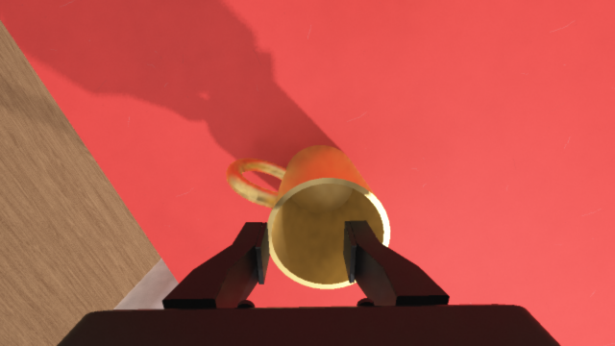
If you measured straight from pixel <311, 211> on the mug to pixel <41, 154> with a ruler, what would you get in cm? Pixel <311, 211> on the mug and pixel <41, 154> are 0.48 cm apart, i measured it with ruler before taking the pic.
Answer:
That 0.48 cm doesn't fit this picture. I'd estimate 113.7 cm.
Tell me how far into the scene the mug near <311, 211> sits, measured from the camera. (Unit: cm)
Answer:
About 23.7 cm
